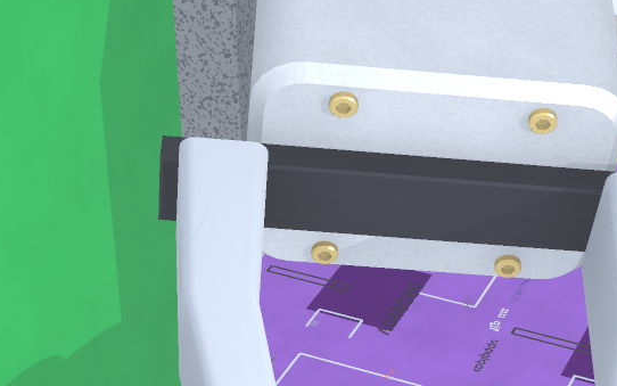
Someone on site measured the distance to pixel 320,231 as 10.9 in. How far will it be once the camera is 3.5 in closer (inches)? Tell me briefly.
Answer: Going by the figure you gave, it's 7.4 in.
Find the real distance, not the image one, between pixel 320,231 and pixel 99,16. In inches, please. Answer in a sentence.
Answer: A straight line from pixel 320,231 to pixel 99,16 would be 12.2 in long.
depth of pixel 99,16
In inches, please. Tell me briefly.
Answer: The depth at pixel 99,16 is 22.6 in.
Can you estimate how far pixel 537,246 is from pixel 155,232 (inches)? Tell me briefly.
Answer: Between pixel 155,232 and pixel 537,246, the distance is 14.8 in.
